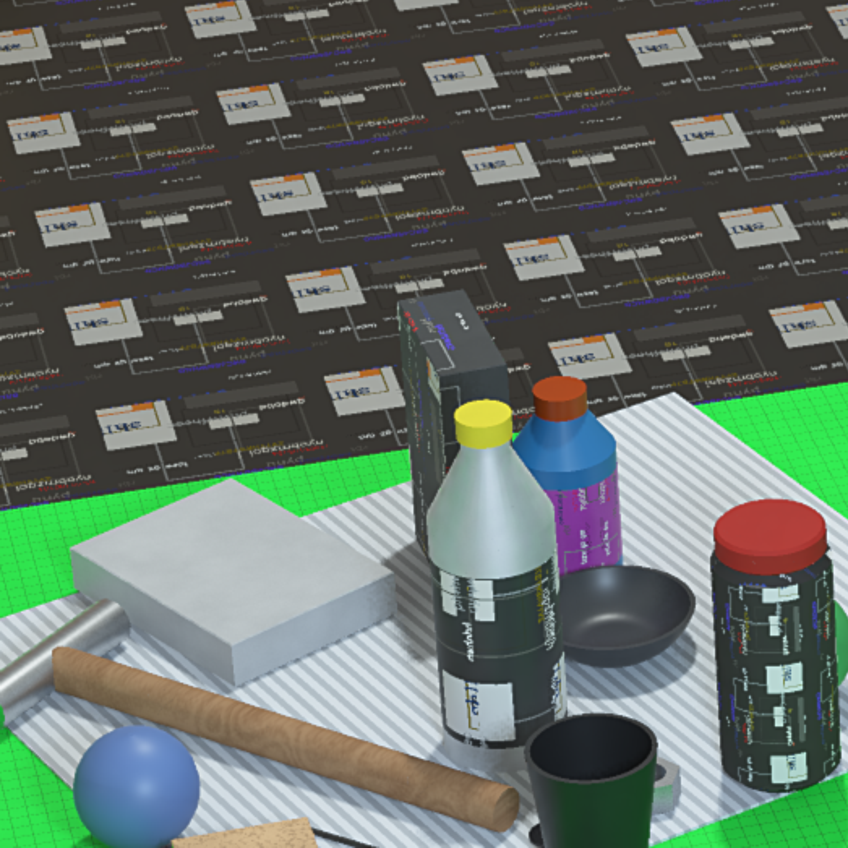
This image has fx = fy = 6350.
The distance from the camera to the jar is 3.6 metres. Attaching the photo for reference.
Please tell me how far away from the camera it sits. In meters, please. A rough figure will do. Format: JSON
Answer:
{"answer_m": 3.6}
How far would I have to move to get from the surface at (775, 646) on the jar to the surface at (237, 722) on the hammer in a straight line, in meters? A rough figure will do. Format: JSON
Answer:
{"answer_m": 0.3}
